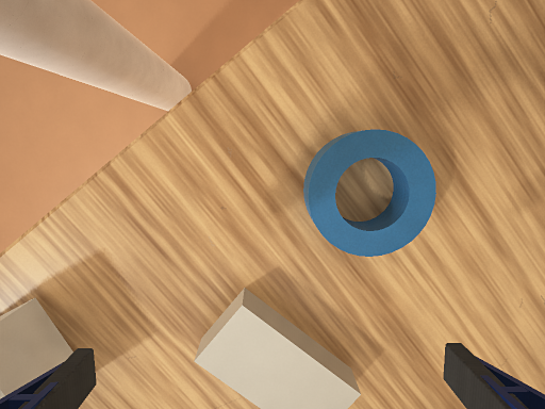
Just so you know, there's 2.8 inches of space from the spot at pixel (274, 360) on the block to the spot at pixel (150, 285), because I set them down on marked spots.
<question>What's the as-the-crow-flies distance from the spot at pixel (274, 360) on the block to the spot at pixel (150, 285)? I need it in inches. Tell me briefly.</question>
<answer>2.8 inches</answer>
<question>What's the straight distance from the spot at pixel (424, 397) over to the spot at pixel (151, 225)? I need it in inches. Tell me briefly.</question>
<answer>Straight line: 6.8 inches.</answer>
